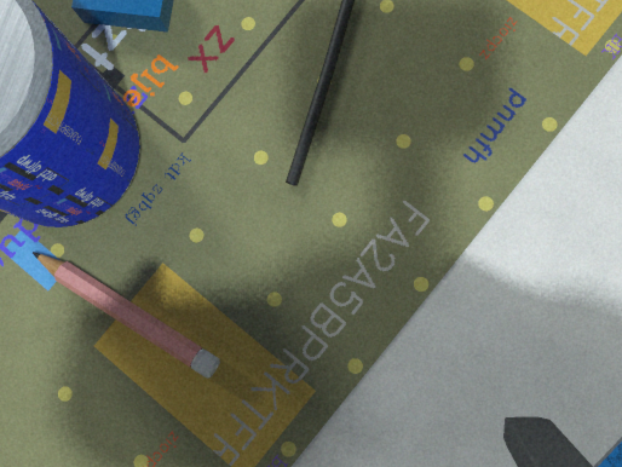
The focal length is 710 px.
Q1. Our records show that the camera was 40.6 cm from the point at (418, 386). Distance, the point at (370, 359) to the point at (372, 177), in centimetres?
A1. 10.7

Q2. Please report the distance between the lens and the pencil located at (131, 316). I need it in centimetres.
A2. 40.6

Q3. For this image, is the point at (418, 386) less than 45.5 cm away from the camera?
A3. yes

